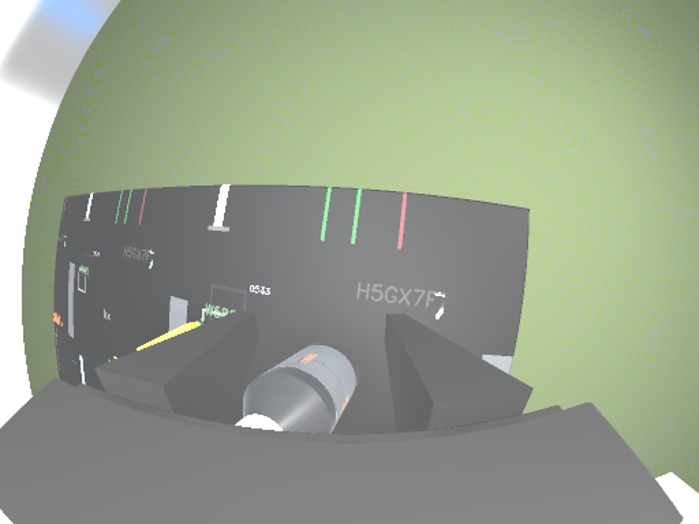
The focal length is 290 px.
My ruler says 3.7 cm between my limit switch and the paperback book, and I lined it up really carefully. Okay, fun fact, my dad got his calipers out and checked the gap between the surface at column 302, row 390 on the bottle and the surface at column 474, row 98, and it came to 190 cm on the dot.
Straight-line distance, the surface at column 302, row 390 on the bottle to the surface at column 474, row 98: 190 cm.
